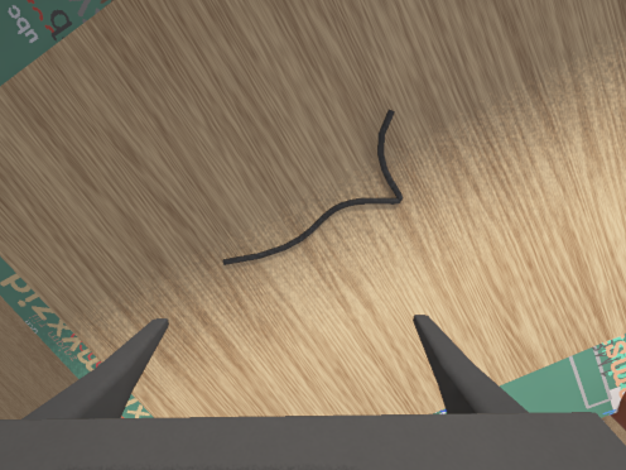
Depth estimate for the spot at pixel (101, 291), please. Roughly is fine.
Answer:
26cm
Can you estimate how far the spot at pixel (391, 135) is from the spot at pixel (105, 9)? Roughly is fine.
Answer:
18cm
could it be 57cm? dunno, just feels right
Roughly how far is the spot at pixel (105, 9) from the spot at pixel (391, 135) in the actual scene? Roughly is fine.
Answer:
18cm
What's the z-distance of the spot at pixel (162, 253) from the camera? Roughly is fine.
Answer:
24cm
